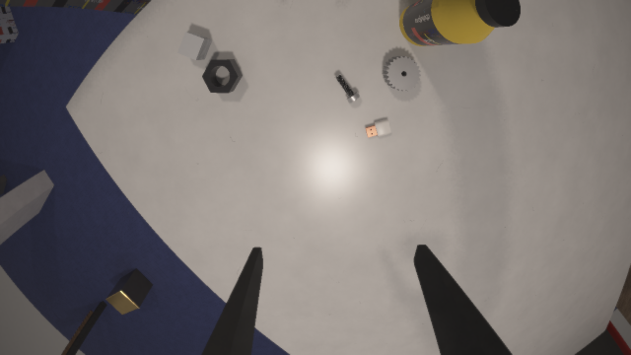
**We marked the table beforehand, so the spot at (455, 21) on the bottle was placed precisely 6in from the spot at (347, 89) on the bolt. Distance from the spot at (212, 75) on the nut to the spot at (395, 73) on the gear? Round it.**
8in.

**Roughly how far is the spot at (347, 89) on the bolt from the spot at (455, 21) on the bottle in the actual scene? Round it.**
6in.

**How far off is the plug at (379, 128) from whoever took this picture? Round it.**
13in.

